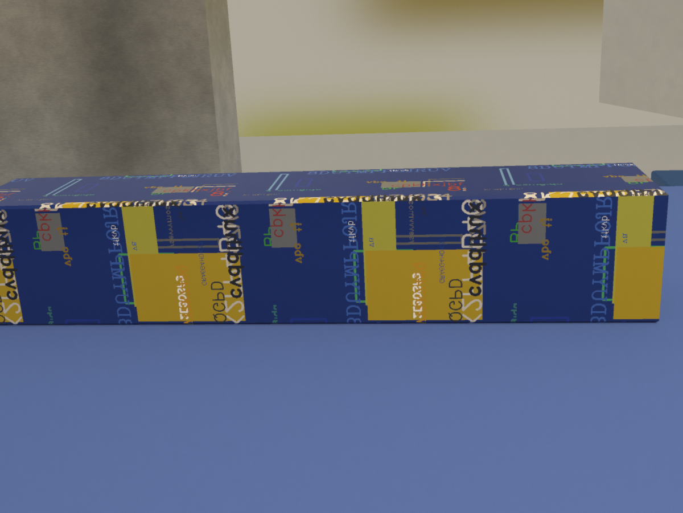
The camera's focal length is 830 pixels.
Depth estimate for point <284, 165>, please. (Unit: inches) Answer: 145.1
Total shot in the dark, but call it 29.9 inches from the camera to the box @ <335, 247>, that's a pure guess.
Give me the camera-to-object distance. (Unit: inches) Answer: 9
